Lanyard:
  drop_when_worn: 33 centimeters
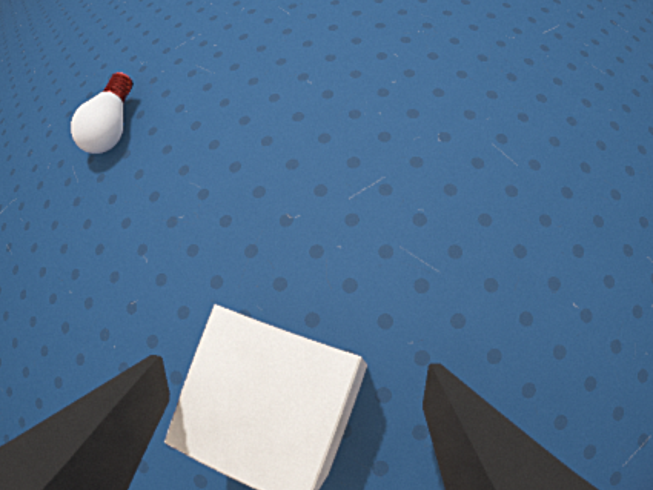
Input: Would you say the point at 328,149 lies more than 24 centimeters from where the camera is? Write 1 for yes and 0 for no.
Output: 0
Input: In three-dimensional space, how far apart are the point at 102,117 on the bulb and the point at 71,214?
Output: Straight line: 6 centimeters.
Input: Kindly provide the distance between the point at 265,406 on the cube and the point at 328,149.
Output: Around 13 centimeters, point to point.
